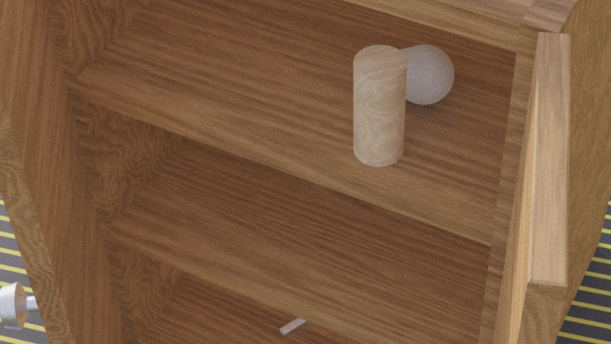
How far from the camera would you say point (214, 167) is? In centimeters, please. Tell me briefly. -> I'd estimate 83.1 cm.
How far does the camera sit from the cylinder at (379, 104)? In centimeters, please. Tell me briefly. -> Roughly 60.4 cm.
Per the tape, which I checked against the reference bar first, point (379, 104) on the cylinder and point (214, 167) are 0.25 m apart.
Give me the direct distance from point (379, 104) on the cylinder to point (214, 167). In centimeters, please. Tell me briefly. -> 25 cm
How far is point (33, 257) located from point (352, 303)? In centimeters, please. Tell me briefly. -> It comes to 22.4 cm.
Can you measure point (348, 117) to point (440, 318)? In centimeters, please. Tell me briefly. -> 15.3 cm
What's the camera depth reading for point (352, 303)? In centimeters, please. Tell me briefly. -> It's 73.7 cm away.
